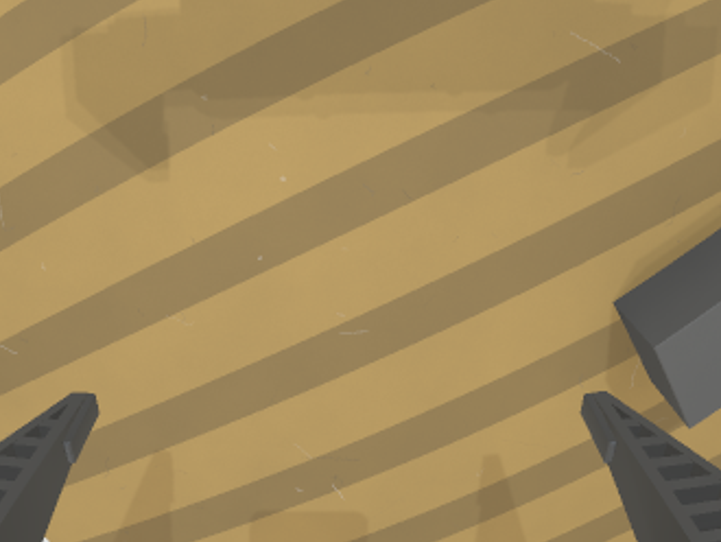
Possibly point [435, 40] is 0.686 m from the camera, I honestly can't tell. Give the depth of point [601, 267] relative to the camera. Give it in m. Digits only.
0.199
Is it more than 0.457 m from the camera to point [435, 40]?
no
